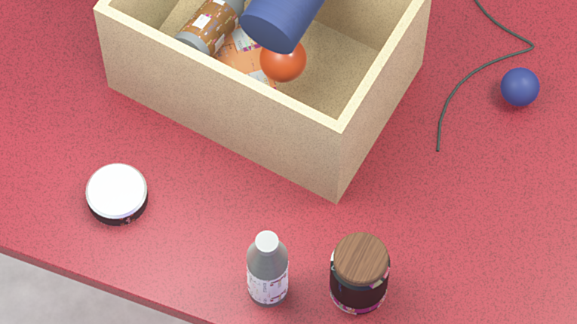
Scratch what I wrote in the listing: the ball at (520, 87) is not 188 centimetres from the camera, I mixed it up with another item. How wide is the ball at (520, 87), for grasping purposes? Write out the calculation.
Depth ≈ 238.3 cm
Edges: (500, 86), (539, 86)
Size in the image = 539 − 500 = 39 px
Focal length ≈ 1670 px
Physical size = depth × size in the image ÷ focal length = 238.3 × 39 ÷ 1670 = 5.6 cm
